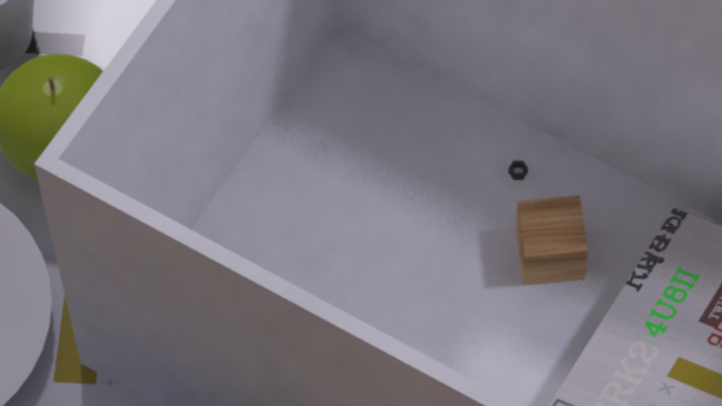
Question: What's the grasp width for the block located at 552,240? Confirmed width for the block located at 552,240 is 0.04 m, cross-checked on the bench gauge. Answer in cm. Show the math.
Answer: Actual span = 4.0 cm, as given
There's nothing to calculate: the width is 4.0 cm.
